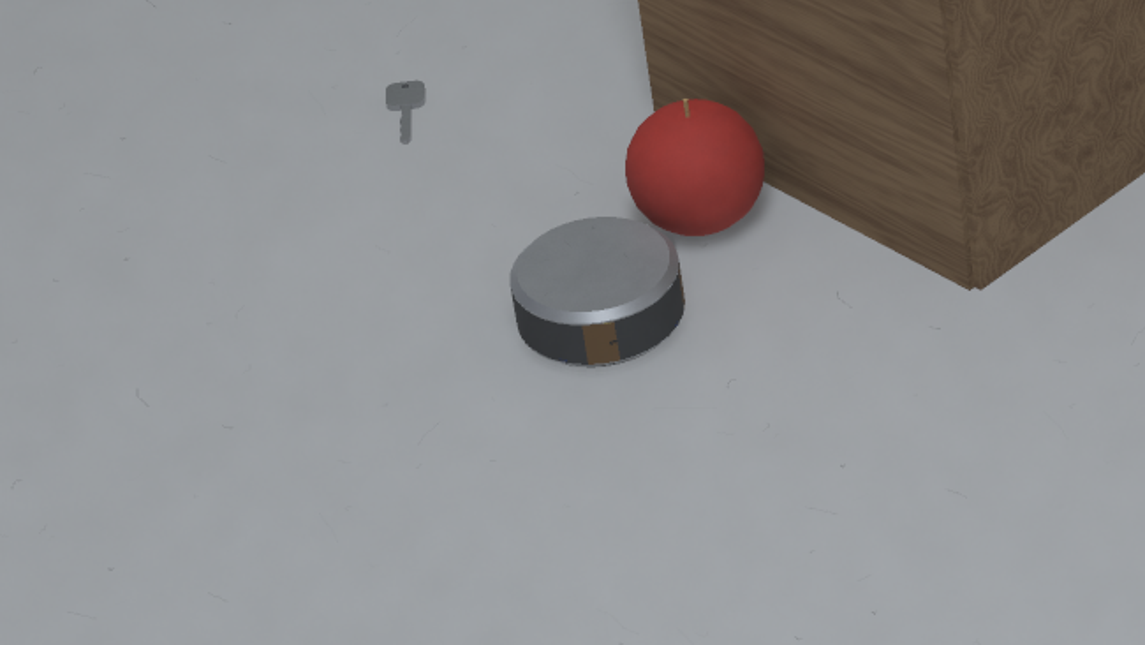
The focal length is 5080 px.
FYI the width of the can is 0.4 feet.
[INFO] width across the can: 0.4 feet
